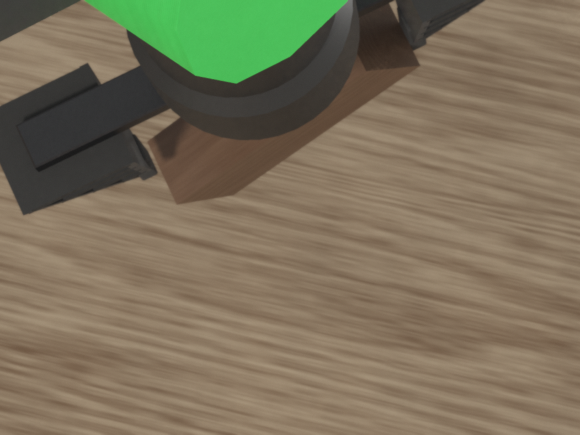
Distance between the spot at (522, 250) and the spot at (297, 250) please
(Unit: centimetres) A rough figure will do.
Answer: 9
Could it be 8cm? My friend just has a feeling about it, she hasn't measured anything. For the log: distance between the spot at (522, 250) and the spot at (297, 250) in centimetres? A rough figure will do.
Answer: 9
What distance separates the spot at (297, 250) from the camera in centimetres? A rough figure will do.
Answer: 93
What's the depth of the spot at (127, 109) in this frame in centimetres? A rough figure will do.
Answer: 58
